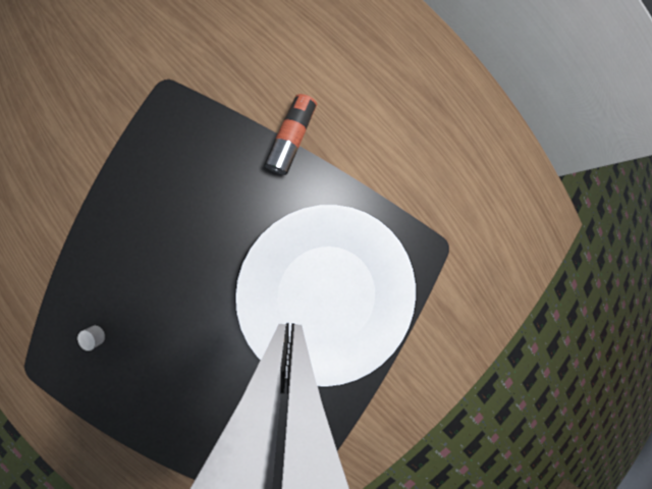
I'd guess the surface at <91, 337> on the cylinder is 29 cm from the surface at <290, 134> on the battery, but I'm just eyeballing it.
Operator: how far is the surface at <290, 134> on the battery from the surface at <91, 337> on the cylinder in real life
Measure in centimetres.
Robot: My estimate is 24 cm.
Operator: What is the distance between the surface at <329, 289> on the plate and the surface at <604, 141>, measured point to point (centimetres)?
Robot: Around 53.2 cm.
